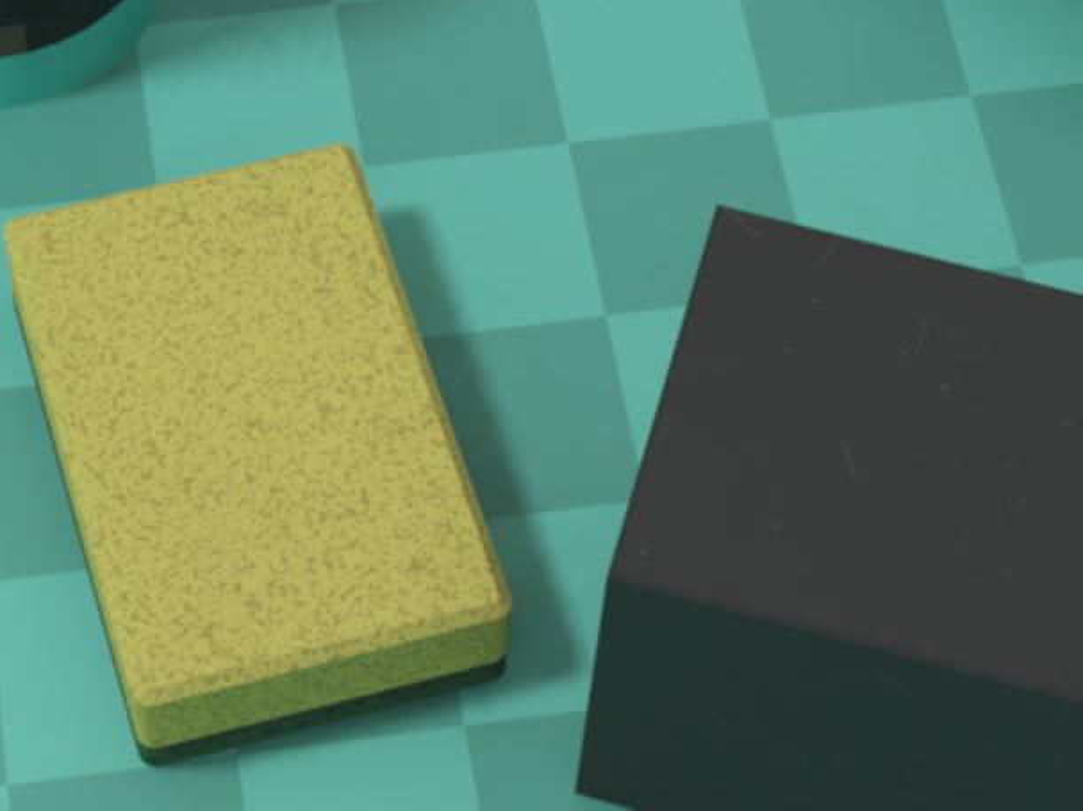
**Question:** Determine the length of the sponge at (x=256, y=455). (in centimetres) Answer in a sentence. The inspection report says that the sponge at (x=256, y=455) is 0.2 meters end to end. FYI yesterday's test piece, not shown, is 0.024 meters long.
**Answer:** The true length of the sponge at (x=256, y=455), not its pixel size, is 20 cm.

